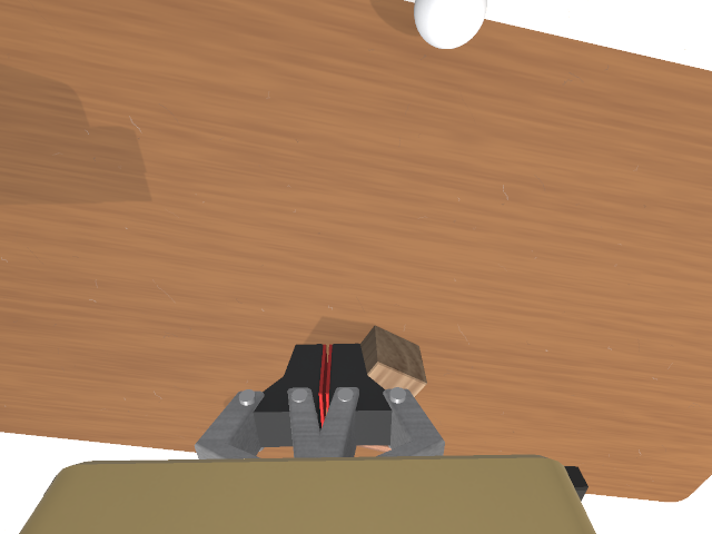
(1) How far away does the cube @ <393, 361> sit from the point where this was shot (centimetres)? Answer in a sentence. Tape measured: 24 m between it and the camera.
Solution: It looks closer to 24.1 cm, so I'd double-check that 24 m.
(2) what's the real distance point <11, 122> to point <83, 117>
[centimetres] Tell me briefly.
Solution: About 3.6 cm apart.
